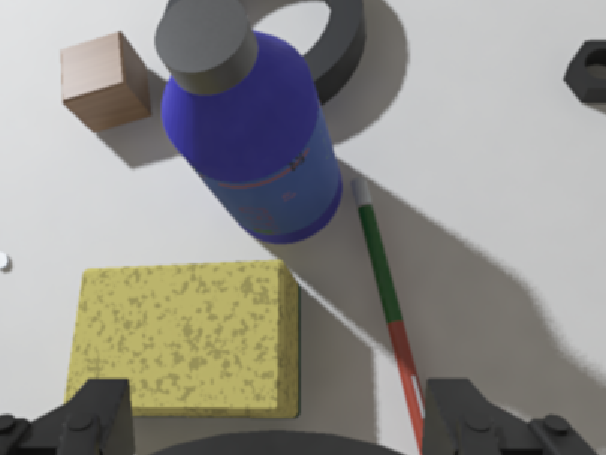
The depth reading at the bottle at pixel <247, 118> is 0.196 metres.
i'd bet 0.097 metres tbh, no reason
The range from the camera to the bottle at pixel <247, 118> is 0.196 metres.
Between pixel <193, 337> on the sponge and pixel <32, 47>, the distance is 0.231 metres.
